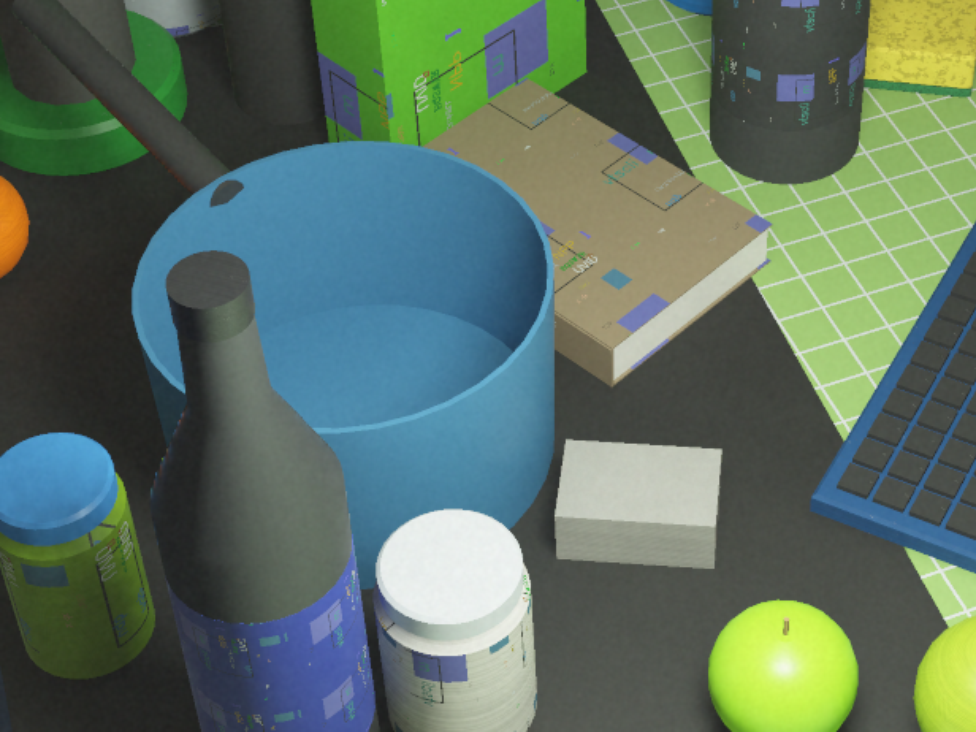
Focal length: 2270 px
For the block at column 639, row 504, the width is 7.7 cm.
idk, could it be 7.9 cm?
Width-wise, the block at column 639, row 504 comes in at 7.7 cm.
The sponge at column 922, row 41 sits 134.7 cm from the camera.
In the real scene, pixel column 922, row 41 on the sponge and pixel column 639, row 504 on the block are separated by 39.6 cm, point to point.
